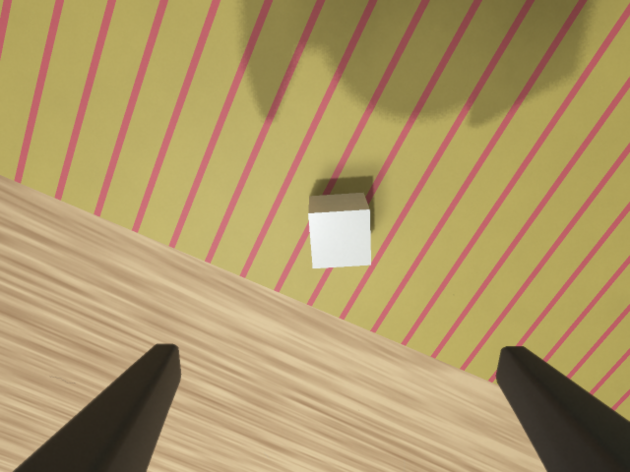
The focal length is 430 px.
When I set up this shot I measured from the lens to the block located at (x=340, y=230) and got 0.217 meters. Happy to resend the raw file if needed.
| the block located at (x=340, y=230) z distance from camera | 0.217 meters |
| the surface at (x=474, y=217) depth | 0.247 meters |
